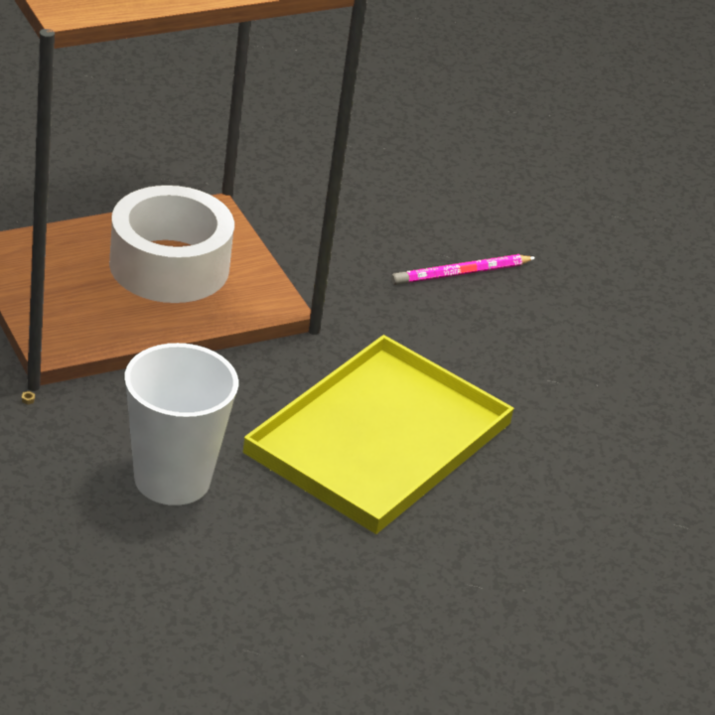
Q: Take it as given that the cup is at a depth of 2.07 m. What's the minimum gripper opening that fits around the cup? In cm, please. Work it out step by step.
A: Depth = 207.0 cm, as given
Edges: (128, 410), (222, 436)
Size in pixels = sqrt((222 - 128)^2 + (436 - 410)^2) = 98 px
Focal length ≈ 2200 px
Actual size = depth * size in pixels / focal length = 207.0 * 98 / 2200 = 9.2 cm
